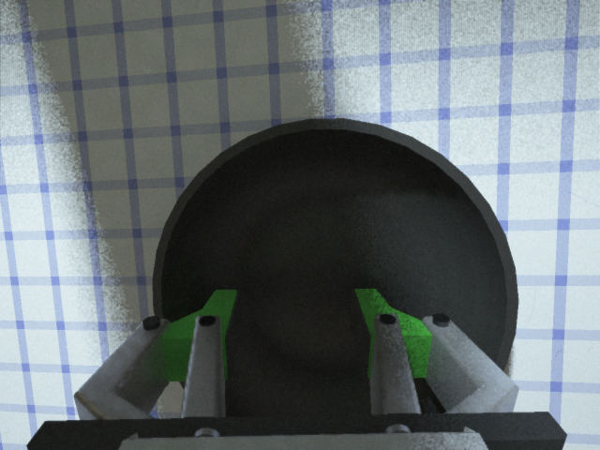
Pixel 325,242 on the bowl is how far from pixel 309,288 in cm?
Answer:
1.8
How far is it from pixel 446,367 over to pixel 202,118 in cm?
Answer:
11.3
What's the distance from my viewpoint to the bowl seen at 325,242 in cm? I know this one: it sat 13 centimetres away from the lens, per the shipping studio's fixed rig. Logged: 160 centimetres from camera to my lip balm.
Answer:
13
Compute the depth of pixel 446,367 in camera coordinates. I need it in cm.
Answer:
9.2
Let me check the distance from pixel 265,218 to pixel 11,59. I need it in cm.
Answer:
12.2
